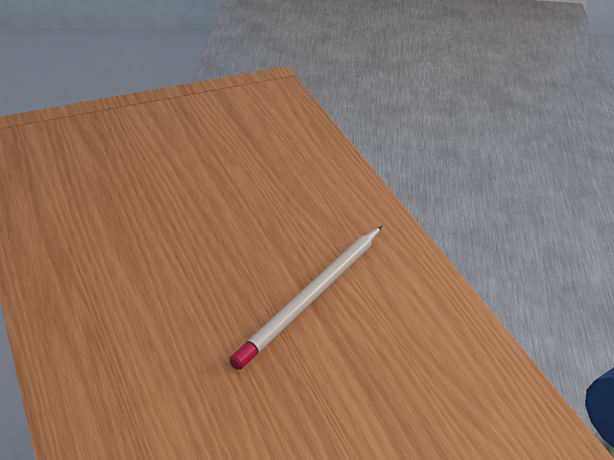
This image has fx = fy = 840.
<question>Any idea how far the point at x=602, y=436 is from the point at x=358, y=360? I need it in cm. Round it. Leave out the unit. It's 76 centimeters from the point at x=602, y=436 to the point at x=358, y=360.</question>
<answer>76</answer>
